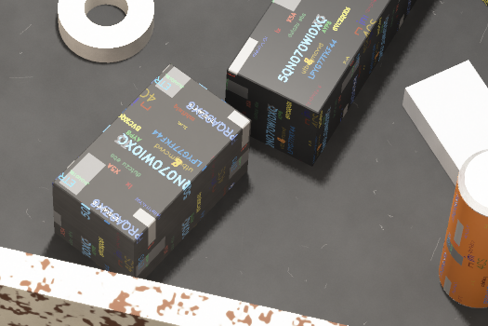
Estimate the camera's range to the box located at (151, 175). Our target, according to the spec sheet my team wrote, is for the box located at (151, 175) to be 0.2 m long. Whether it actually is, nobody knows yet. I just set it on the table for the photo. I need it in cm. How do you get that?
Actual size ~ 14.3 cm
Edge pixels: (80, 250), (222, 99)
Apparent size = sqrt((222 - 80)**2 + (250 - 99)**2) = 207 px
Focal length ~ 2690 px
Depth = focal length * actual size / apparent size = 2690 * 14.3 / 207 = 185.8 cm
